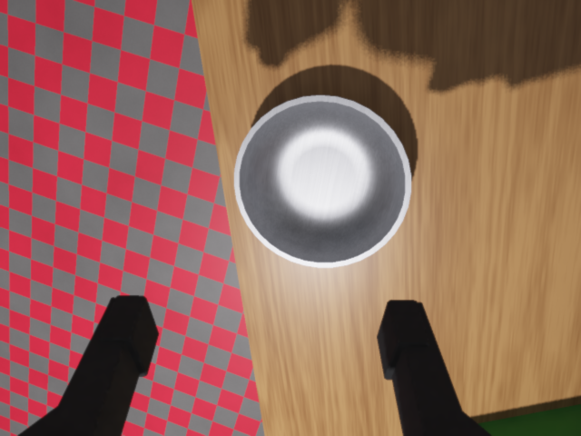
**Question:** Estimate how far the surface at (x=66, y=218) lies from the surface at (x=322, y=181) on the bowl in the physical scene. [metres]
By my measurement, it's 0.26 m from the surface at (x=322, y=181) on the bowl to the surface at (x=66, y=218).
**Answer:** I'll go with the given 0.26 m.

